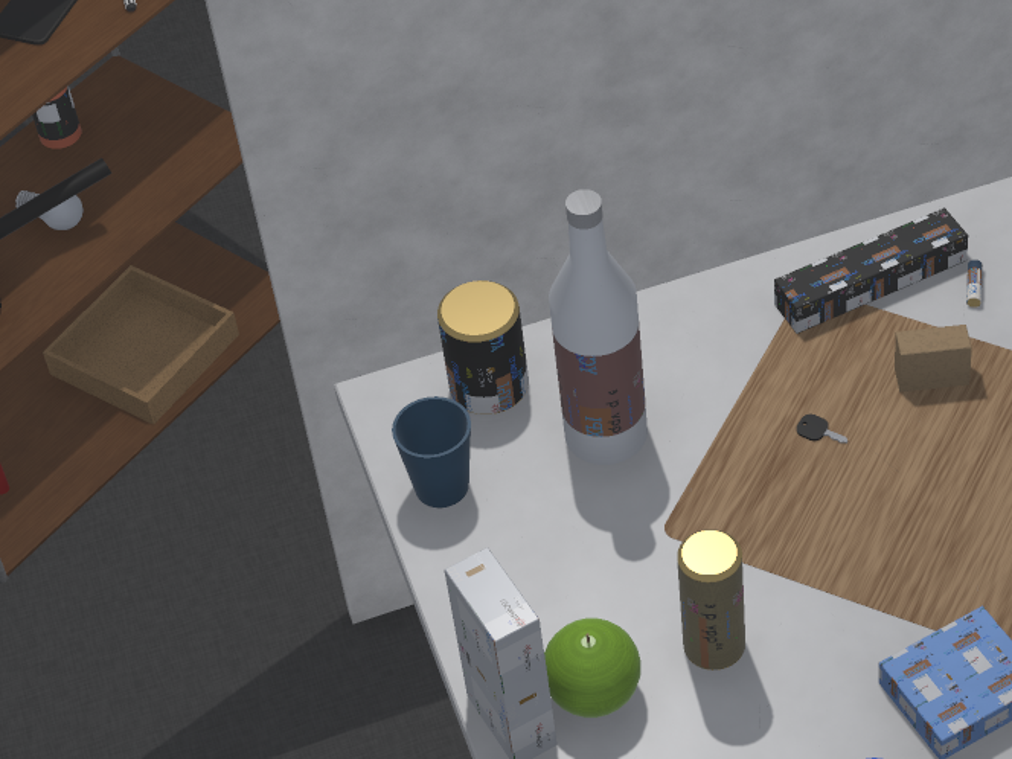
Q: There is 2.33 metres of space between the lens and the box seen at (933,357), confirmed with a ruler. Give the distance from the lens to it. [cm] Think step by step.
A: Depth ≈ 233.0 cm (your figure)
No estimate is needed, so the answer is 233.0 cm.
